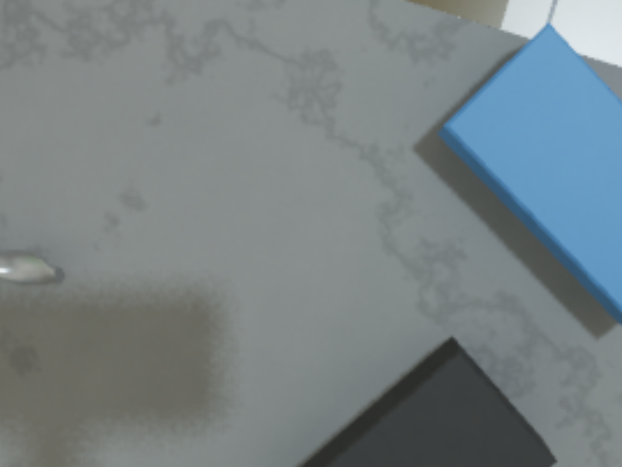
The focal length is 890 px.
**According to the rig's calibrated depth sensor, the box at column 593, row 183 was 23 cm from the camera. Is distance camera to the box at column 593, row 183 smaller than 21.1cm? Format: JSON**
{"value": false}

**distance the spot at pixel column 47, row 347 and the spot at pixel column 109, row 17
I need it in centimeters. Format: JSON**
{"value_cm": 9.8}

